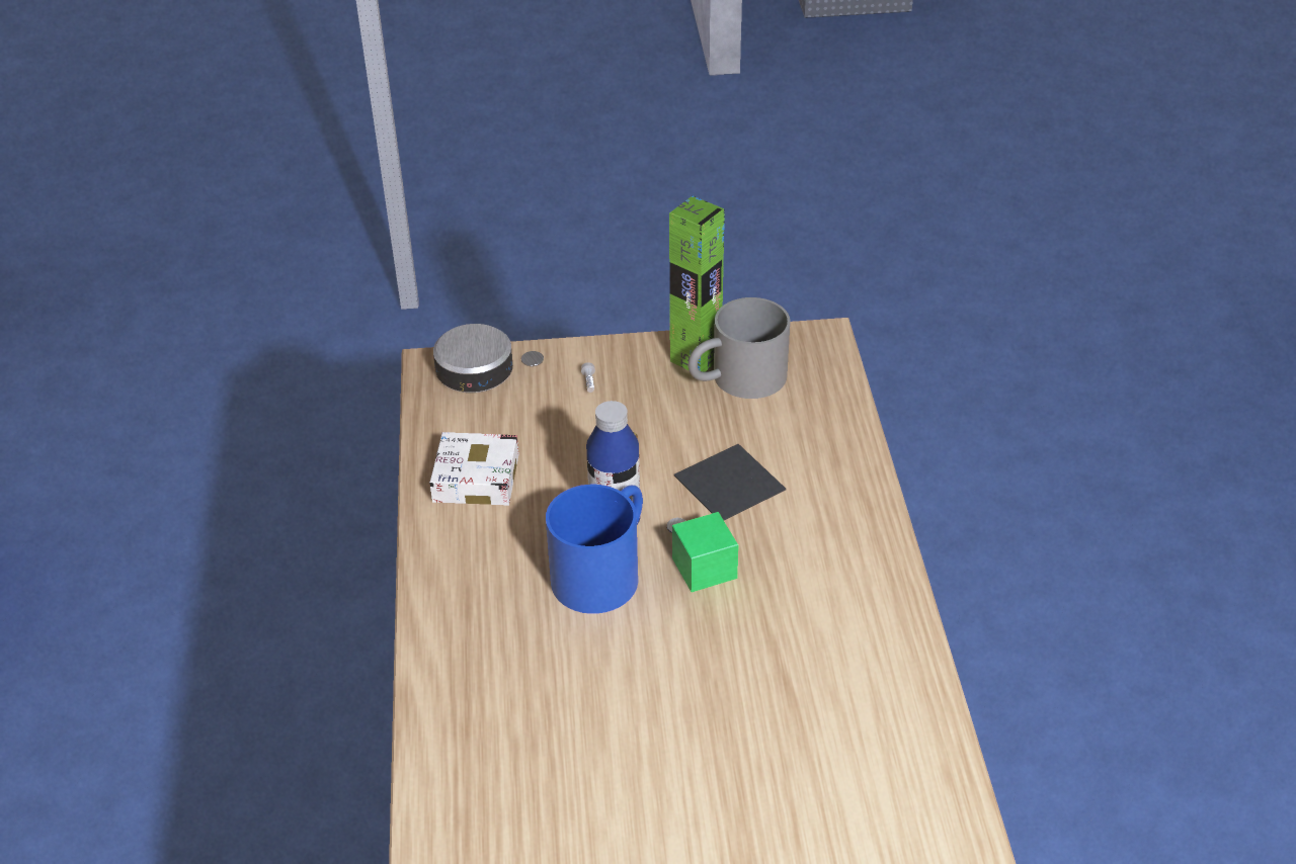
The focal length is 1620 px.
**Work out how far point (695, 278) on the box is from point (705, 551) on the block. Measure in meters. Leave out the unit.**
0.33

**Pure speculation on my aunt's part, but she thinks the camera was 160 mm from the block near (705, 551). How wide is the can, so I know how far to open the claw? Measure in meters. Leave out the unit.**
0.08

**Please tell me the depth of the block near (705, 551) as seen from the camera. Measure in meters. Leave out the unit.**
1.51

